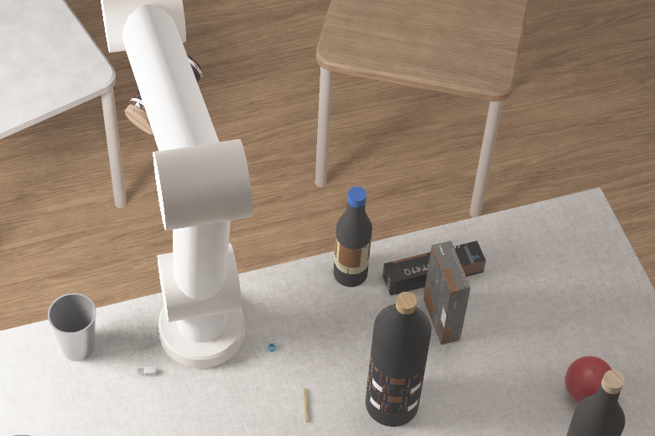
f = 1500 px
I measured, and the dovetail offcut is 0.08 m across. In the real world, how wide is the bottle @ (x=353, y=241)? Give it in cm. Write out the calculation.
Distance from the camera ~ 250.0 cm
Endpoints: (335, 235), (370, 238)
Apparent size = sqrt((370 - 335)**2 + (238 - 235)**2) = 35 px
Physical size = distance from the camera * apparent size / focal length = 250.0 * 35 / 1500 = 5.8 cm
